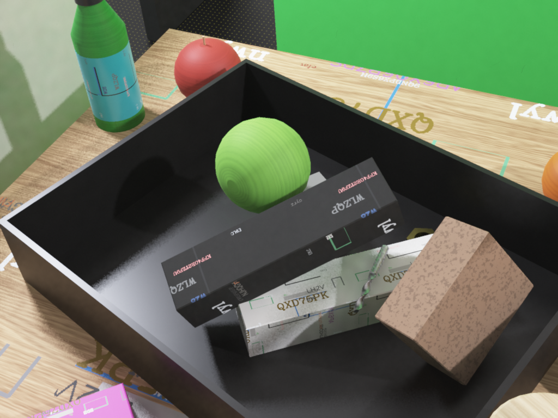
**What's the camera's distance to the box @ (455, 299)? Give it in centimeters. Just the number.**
52.2

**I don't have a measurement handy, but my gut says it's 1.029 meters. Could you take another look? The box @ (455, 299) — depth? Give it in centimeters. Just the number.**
52.2

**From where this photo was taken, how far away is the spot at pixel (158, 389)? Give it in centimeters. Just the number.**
58

